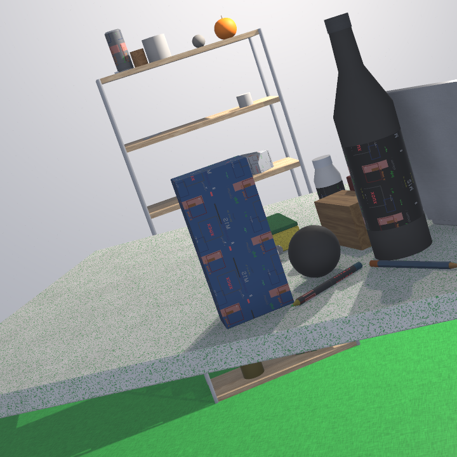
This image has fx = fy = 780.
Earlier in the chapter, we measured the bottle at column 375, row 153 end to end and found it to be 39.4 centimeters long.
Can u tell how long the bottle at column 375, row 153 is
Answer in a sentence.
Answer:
The span of the bottle at column 375, row 153 along its longest direction is 39.4 centimeters.
